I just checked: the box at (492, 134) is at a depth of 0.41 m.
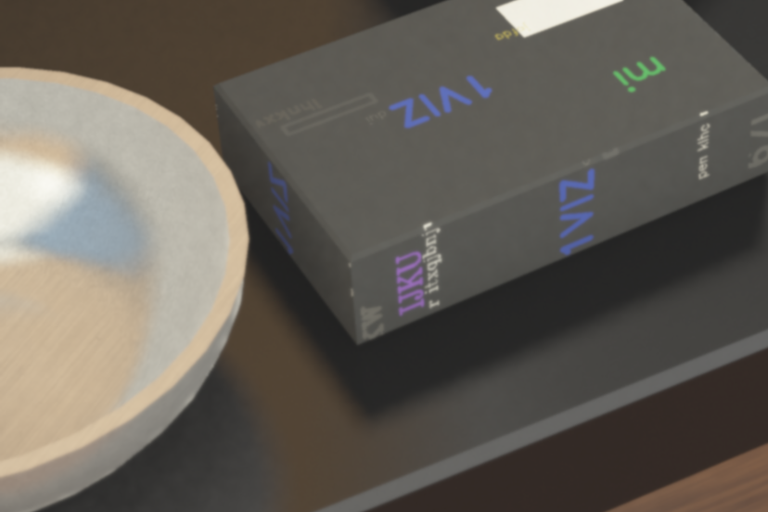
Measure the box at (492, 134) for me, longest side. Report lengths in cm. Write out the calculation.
Depth ~ 41.0 cm (given)
Edges: (266, 223), (716, 33)
Span in pixels = sqrt((716 - 266)**2 + (223 - 33)**2) = 488 px
Focal length ~ 2330 px
Real span = depth * span in pixels / focal length = 41.0 * 488 / 2330 = 8.6 cm
